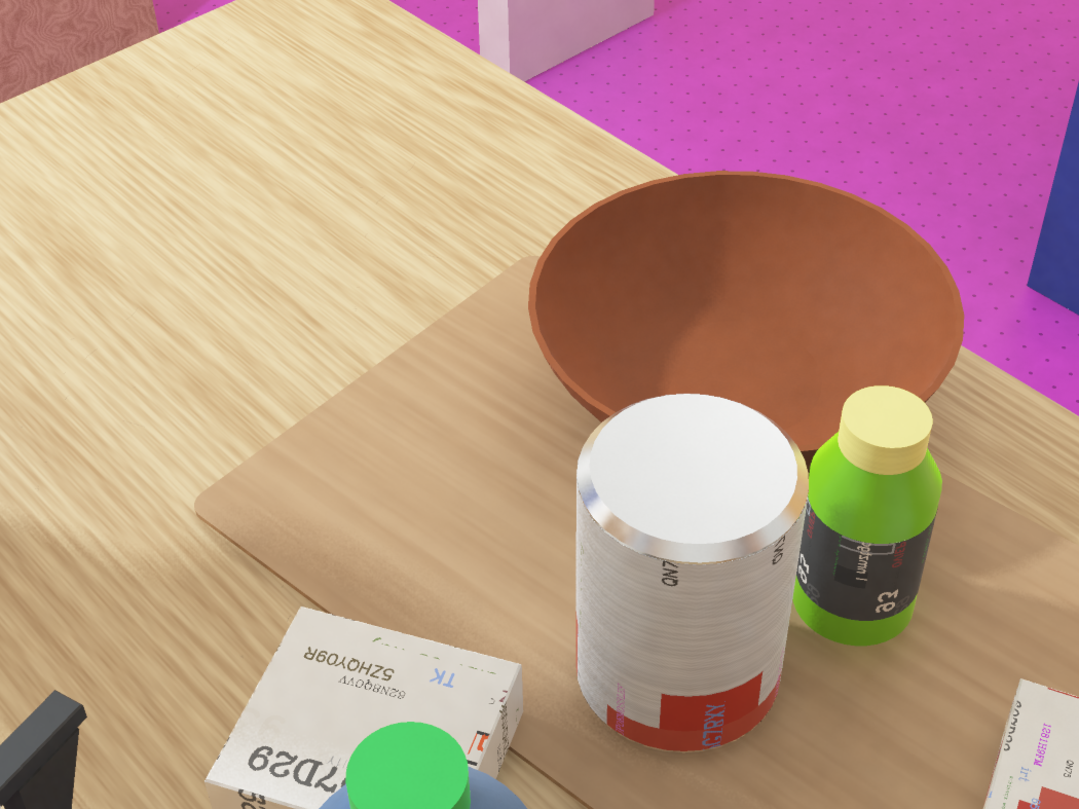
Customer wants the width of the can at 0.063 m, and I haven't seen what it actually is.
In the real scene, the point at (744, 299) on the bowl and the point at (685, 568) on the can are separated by 0.262 m, point to point.
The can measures 0.071 m across.
